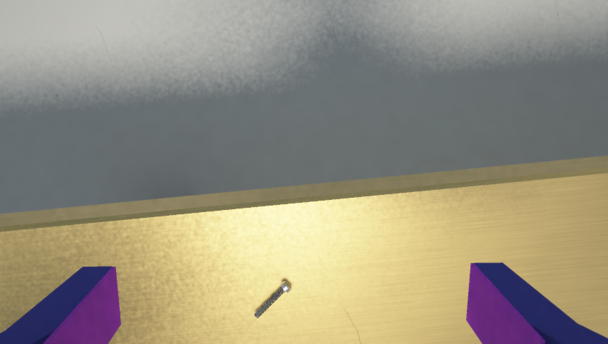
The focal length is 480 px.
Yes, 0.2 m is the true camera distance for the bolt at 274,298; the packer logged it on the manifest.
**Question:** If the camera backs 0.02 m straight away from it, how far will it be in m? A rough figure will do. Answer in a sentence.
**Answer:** That comes to 0.22 m.

